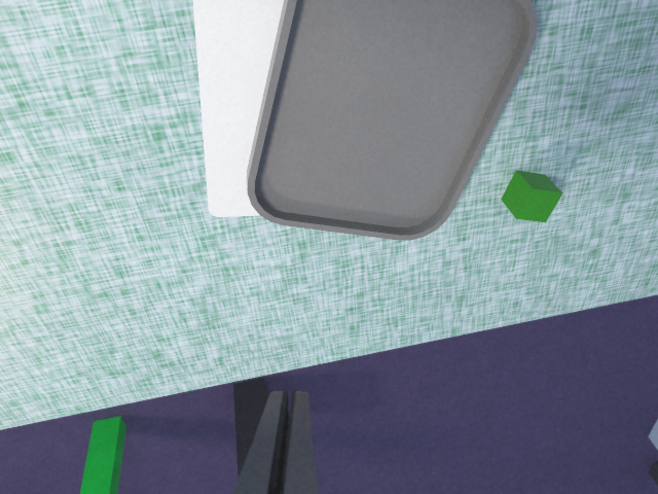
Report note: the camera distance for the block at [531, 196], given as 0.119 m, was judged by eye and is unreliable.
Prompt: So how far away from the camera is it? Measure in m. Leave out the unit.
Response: 0.445

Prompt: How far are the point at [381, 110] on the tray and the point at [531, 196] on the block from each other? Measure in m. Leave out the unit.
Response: 0.149

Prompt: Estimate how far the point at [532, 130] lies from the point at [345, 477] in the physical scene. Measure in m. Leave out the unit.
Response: 2.416

